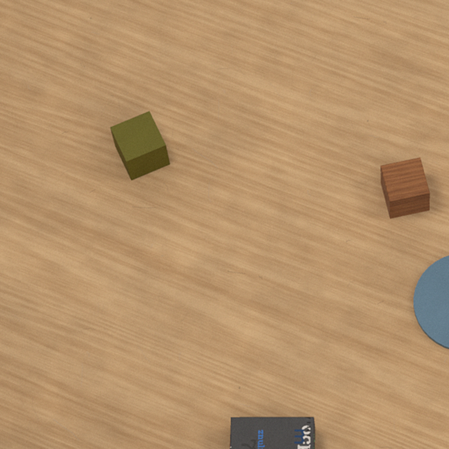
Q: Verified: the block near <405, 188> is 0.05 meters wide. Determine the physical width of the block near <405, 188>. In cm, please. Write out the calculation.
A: Real size ~ 5.0 cm (given)
So the width is 5.0 cm.
